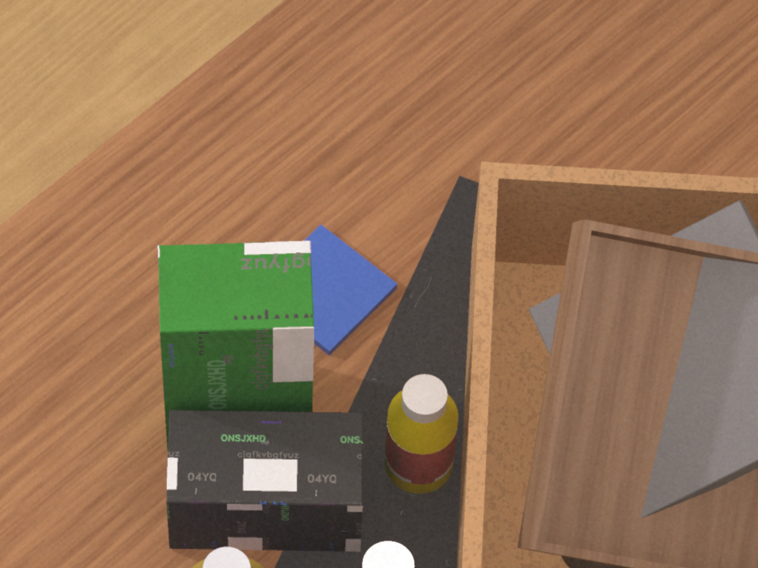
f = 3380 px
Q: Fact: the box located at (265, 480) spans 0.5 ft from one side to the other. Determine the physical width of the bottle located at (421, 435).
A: 0.2 ft
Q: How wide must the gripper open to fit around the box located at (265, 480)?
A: 0.5 ft
